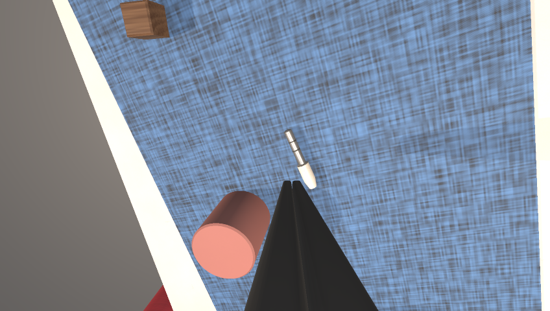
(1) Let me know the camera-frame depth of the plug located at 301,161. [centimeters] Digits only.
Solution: 19.8
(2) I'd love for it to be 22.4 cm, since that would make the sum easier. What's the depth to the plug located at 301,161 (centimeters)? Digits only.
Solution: 19.8
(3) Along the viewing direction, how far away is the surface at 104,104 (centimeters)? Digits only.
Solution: 22.9
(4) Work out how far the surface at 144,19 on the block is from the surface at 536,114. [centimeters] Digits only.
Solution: 26.7
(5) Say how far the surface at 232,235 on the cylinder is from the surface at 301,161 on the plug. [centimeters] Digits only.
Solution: 7.5
